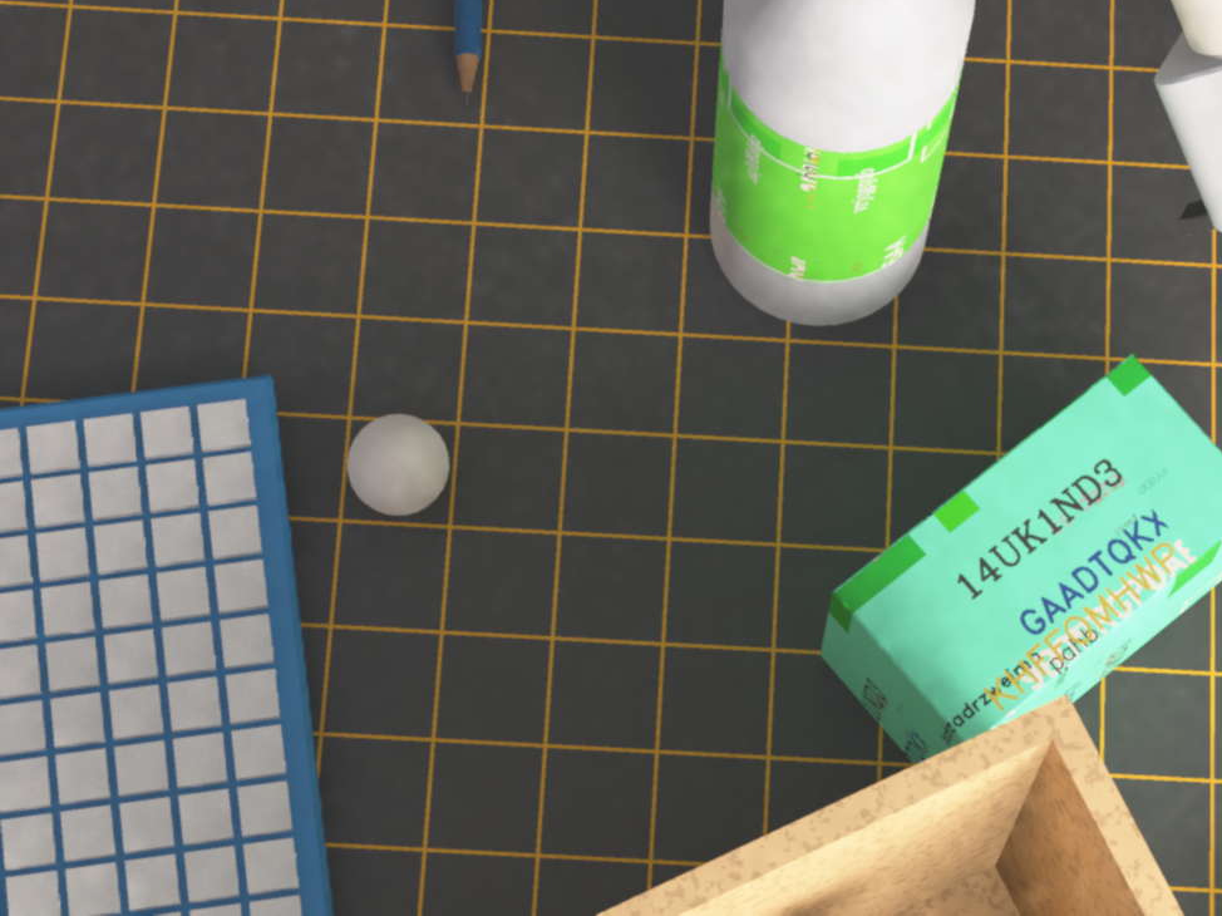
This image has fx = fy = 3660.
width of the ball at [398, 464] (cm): 3.3
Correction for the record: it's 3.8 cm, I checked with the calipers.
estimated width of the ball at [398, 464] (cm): 3.8
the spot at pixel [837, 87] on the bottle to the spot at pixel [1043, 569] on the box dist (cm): 20.3
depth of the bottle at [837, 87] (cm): 124.6
